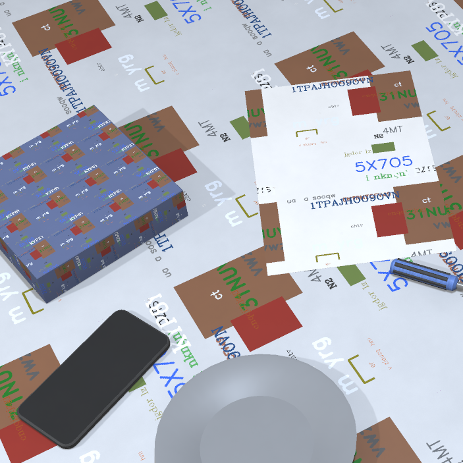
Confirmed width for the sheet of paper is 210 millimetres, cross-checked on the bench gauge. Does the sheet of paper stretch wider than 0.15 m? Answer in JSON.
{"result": true}

